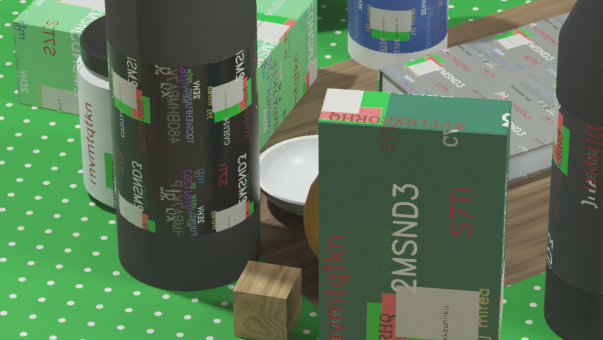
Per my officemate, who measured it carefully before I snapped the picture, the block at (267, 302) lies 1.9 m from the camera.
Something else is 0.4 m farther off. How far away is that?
That comes to 2.3 m.
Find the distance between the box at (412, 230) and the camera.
The camera is 1.8 m from the box at (412, 230).
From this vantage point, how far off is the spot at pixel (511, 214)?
It's 2.07 m away.
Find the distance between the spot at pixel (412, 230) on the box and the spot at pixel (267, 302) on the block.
It comes to 0.15 m.
